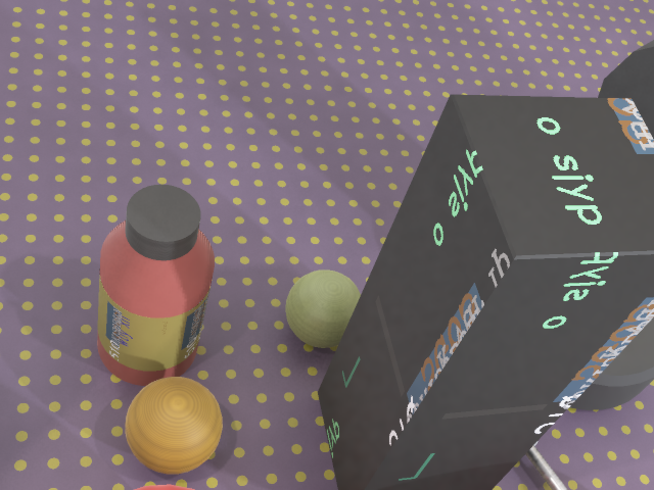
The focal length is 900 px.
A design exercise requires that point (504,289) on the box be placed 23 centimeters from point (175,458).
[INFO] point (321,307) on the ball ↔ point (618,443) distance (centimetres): 17.7
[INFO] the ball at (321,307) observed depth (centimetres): 43.8
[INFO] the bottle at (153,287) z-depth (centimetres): 37.3
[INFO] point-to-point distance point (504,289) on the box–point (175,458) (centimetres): 18.3
